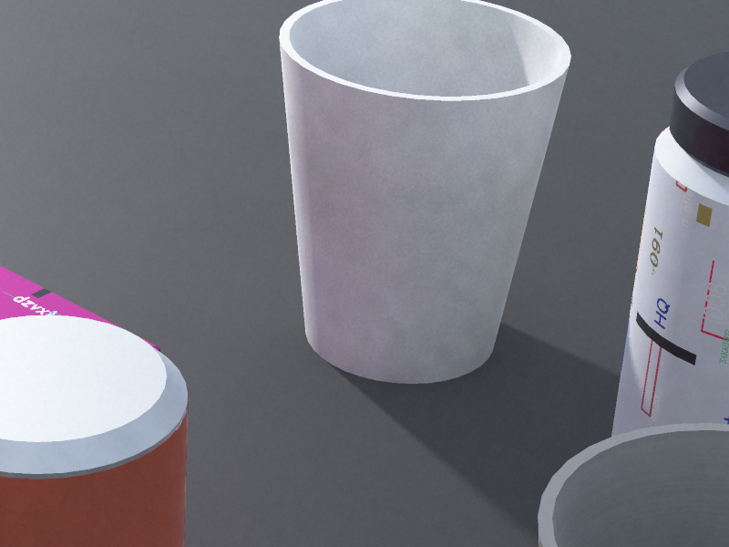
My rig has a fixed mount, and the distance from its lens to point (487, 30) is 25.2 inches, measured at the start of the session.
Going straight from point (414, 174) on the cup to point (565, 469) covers 7 inches.
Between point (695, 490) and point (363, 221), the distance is 7.1 inches.
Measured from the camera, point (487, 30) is 25.2 inches away.
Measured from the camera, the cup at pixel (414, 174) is 22.8 inches away.
